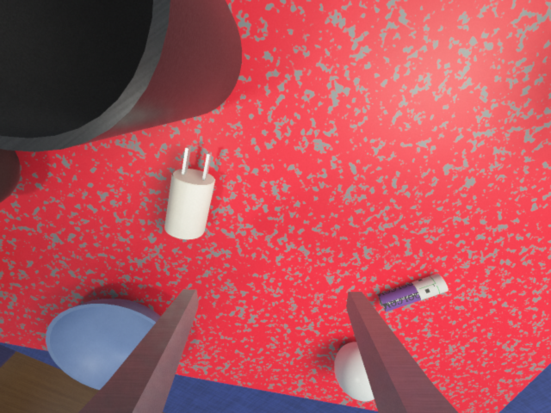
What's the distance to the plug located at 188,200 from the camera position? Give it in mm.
Approximately 152 millimetres.
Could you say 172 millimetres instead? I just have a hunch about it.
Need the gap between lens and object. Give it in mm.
Maybe 152 millimetres.
